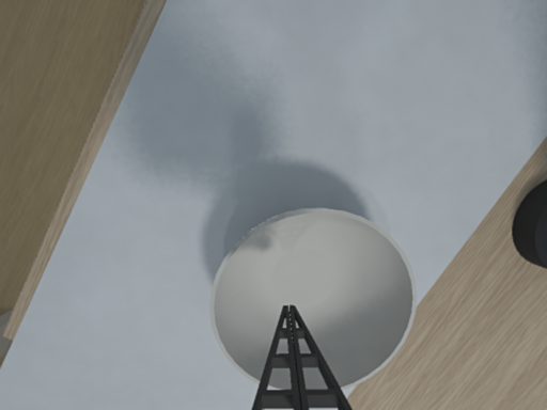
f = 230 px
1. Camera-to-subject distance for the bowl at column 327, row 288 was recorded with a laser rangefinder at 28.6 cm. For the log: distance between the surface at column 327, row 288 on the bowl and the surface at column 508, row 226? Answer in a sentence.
I get 24.4 cm.
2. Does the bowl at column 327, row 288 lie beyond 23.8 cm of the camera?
yes
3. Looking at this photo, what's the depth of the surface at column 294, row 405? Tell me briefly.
Depth: 12.1 cm.
